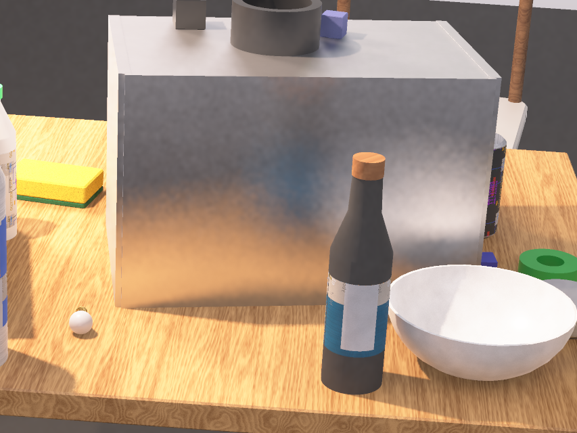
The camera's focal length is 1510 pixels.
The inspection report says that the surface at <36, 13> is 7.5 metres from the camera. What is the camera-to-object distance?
7.5 metres.
